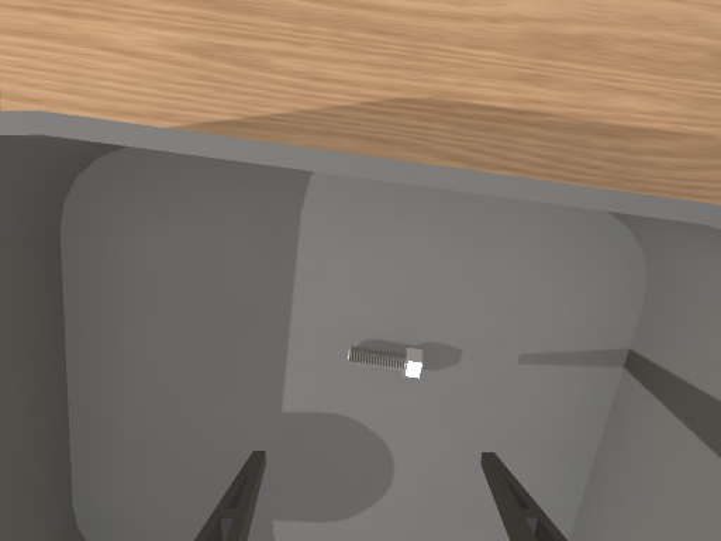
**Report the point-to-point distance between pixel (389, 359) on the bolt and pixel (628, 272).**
0.114 m

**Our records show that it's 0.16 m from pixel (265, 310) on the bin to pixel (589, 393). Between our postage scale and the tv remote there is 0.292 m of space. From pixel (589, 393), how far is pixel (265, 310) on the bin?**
0.16 m

